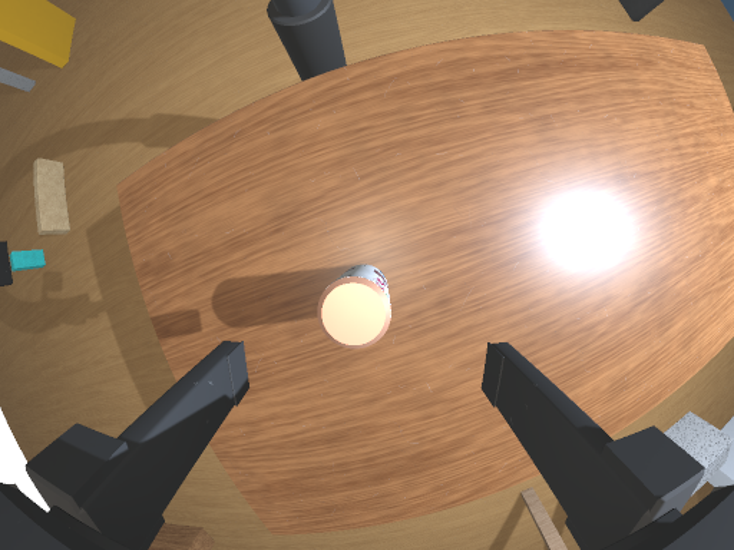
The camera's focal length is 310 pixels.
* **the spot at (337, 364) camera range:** 36.1 centimetres
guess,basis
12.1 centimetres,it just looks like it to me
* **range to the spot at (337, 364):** 36.1 centimetres
